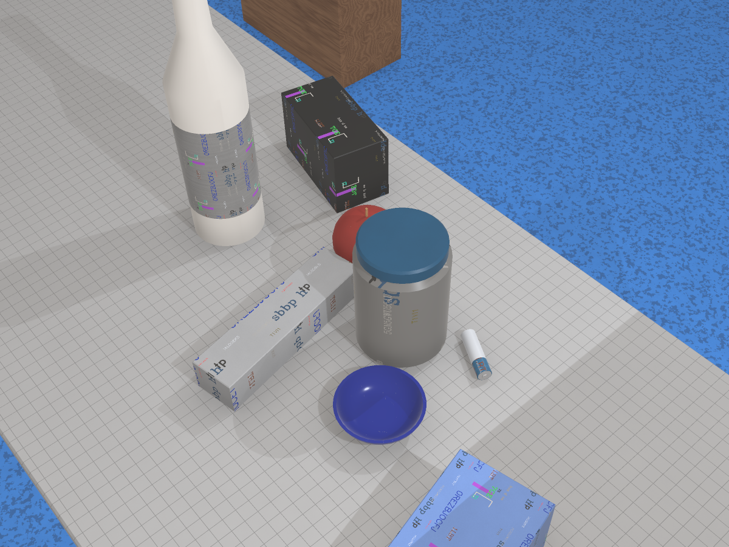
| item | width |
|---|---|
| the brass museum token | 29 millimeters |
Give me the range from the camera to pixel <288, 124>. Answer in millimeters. 1021
